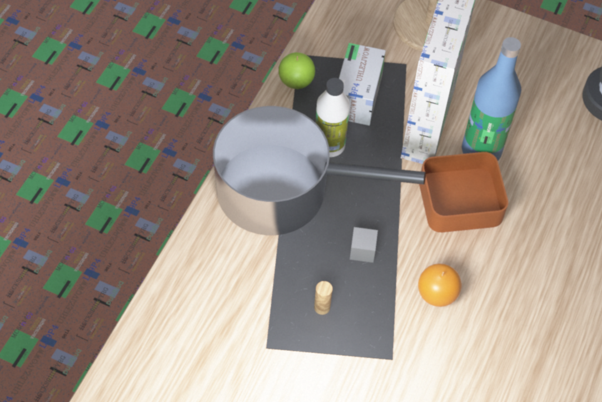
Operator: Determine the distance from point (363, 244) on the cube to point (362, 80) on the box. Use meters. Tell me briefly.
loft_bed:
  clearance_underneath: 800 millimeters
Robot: 0.33 metres or so.
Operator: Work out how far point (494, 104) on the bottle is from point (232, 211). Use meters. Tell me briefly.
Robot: Roughly 0.49 metres in a straight line.
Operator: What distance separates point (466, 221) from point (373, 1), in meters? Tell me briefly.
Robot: Around 0.55 metres, point to point.
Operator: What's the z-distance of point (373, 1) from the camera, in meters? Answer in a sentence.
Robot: It's about 2.38 metres away.
